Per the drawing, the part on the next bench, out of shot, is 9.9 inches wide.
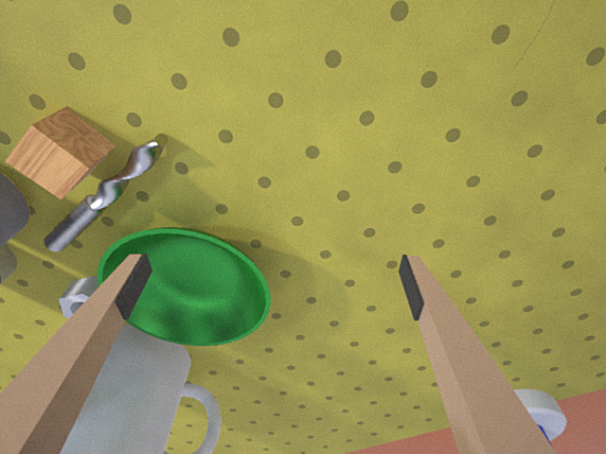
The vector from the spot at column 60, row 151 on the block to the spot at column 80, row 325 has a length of 4 inches.
